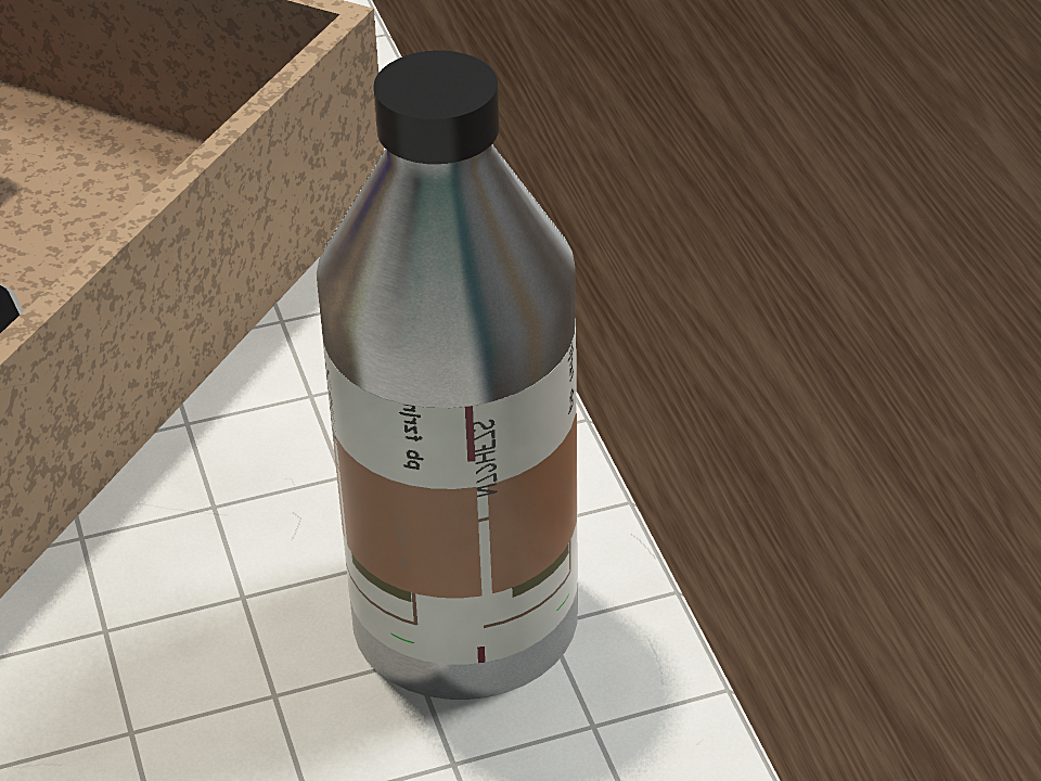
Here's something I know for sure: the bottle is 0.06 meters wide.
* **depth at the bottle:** 0.53 meters
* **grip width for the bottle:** 0.06 meters
